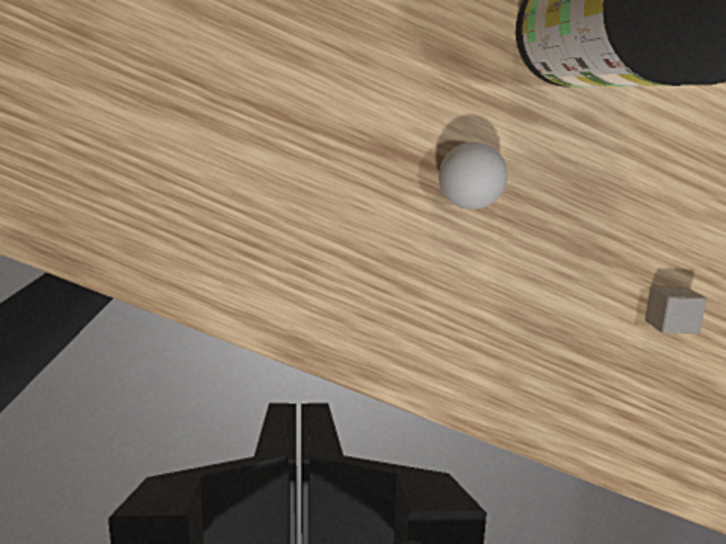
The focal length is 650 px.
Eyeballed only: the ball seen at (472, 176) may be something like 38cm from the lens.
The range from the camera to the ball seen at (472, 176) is 37.5cm.
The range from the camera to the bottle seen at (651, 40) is 25.3cm.
